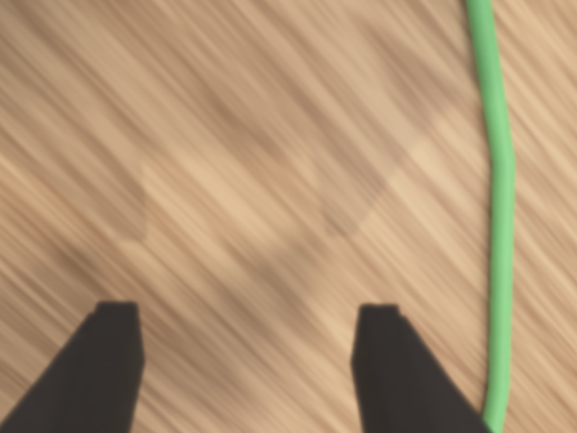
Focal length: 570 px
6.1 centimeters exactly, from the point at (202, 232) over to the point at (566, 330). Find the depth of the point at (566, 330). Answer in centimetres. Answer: That's 9.4 centimeters.
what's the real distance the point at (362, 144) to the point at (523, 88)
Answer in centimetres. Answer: It comes to 2.5 centimeters.
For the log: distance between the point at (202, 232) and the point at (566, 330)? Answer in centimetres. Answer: It comes to 6.1 centimeters.
